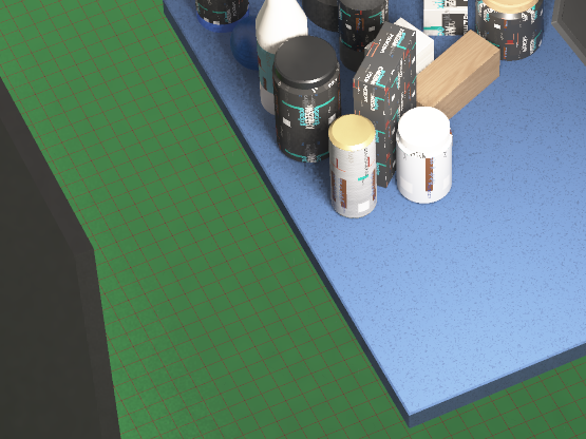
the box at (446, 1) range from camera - 396 cm
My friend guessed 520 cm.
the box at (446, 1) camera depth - 396 cm
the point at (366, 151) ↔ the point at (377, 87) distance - 8 cm
